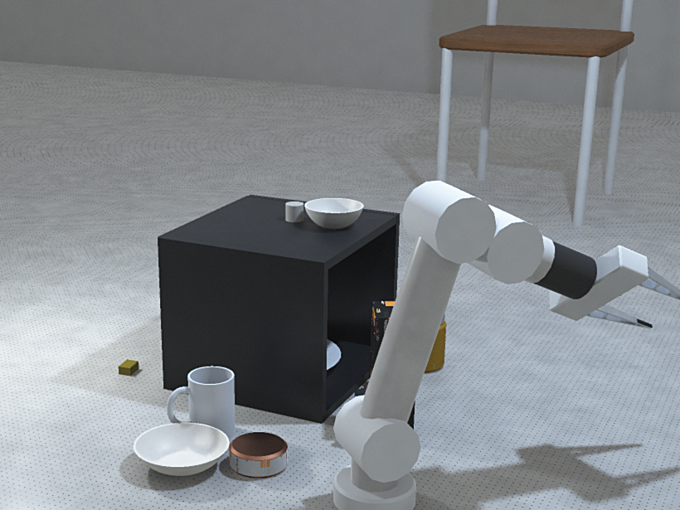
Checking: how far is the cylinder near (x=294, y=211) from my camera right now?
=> around 182 cm
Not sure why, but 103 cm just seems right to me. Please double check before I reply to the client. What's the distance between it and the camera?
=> around 182 cm
